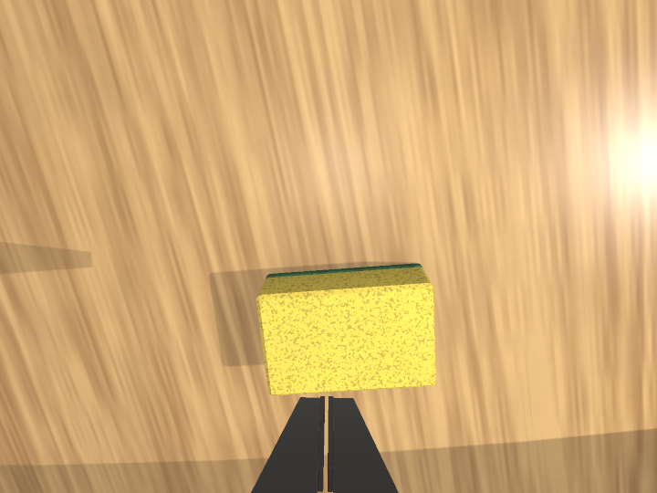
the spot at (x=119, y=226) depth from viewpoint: 10.4 inches
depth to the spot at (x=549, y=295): 10.6 inches
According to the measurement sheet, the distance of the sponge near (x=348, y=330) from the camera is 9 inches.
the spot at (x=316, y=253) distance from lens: 10 inches
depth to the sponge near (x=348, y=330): 9 inches
